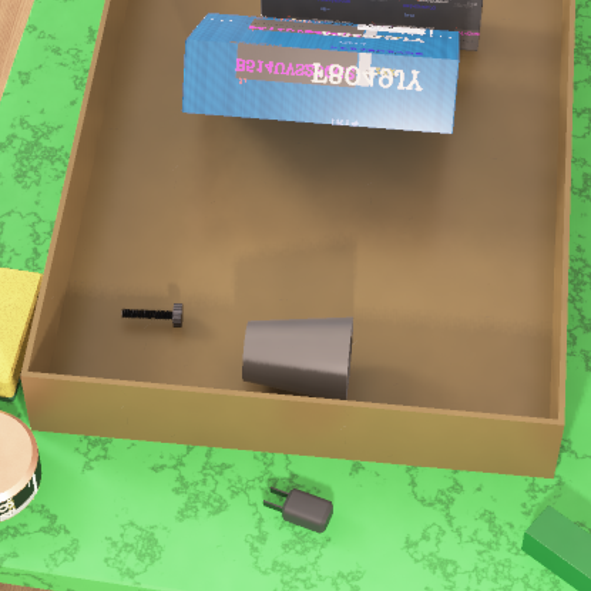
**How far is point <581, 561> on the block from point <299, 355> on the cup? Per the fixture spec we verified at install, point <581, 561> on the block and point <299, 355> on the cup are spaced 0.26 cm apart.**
0.26 cm can't be right. It looks like about 0.26 m.

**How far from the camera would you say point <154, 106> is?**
1.72 m

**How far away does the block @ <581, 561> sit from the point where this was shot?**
1.43 m

